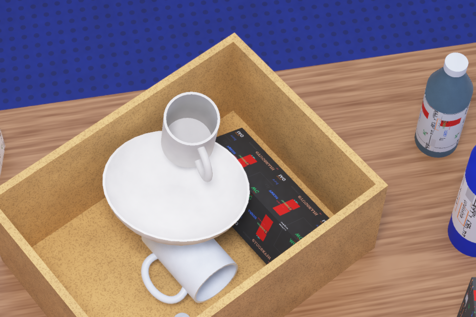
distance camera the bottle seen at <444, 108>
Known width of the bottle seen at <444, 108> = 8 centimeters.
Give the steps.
Physical size = 8.0 cm (your figure)
Endpoints: (423, 99), (467, 110)
Size in the image = sqrt((467 - 423)^2 + (110 - 99)^2) = 45 px
Focal length ≈ 1270 px
Distance from the camera = focal length * physical size / size in the image = 1270 * 8.0 / 45 = 225.8 cm
